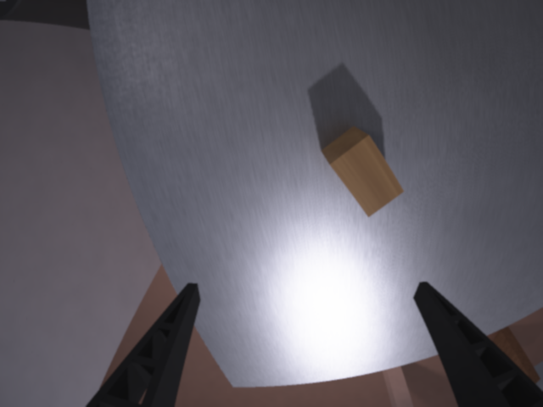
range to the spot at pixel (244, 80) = 7 inches
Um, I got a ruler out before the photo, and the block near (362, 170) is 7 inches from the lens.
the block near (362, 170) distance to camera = 7 inches
